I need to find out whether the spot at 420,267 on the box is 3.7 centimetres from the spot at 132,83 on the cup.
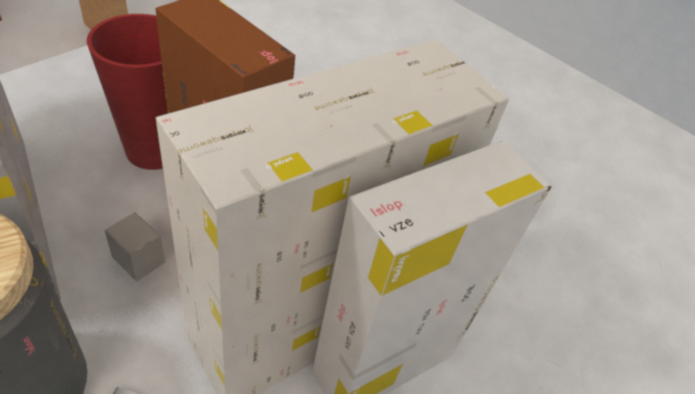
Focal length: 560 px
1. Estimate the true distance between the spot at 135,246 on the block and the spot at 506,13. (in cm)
210.1 centimetres
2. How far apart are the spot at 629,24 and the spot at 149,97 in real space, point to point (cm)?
234.9 centimetres
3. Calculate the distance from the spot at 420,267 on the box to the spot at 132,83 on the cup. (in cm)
26.7 centimetres
